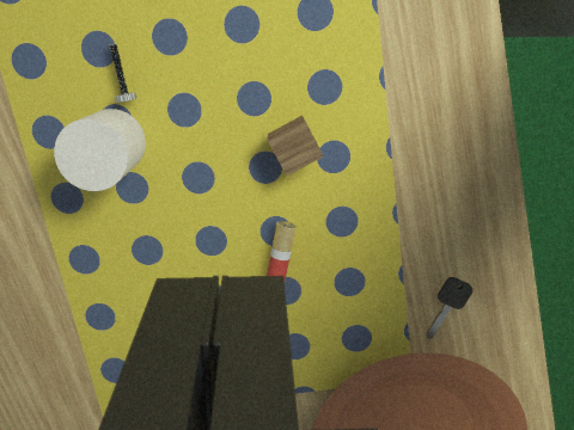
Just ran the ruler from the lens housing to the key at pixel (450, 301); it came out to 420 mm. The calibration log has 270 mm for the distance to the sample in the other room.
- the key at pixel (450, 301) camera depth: 420 mm.
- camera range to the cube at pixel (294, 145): 357 mm.
